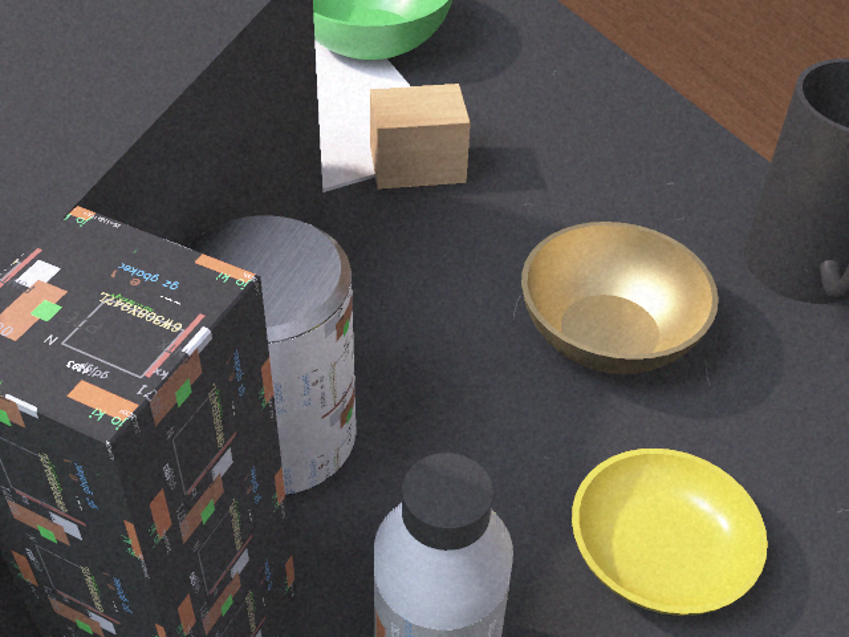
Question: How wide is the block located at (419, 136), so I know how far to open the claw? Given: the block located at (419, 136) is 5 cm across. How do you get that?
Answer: Physical size ≈ 5.0 cm (as stated)
No estimate is needed, so the answer is 5.0 cm.
